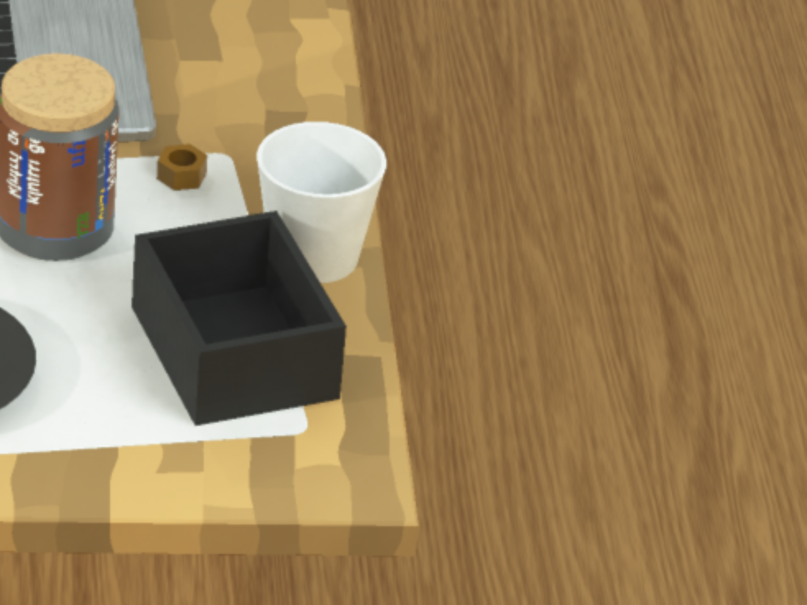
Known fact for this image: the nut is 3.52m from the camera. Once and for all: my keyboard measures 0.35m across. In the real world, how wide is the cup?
0.11m wide.
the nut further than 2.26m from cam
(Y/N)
Y
